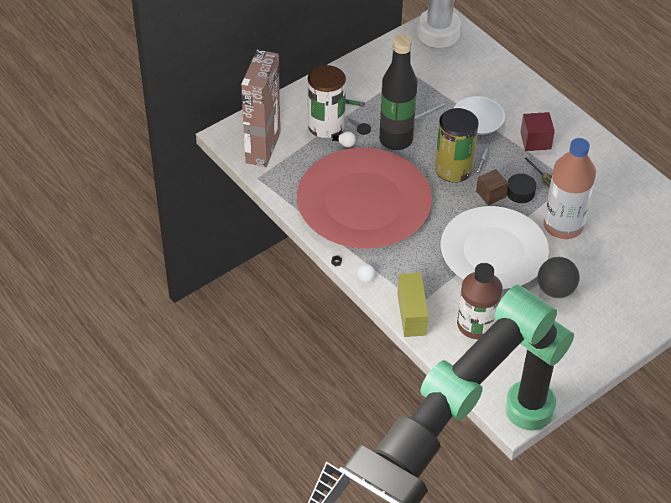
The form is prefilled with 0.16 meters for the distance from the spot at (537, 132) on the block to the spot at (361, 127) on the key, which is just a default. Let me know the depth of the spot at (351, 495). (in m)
2.77
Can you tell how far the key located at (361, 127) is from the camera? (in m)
2.53
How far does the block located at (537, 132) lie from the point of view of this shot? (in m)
2.47
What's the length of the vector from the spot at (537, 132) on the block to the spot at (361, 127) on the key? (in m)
0.31
